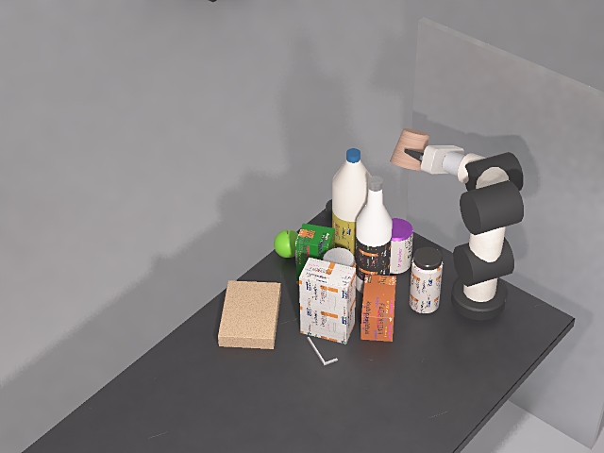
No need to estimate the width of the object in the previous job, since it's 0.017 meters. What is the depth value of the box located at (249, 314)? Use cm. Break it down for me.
Actual span ≈ 11.6 cm
Opposite edges: (223, 311), (276, 318)
Span in pixels = √((276 − 223)² + (318 − 311)²) = 53 px
Focal length ≈ 1110 px
Depth = focal length × actual span / span in pixels = 1110 × 11.6 / 53 = 242.9 cm
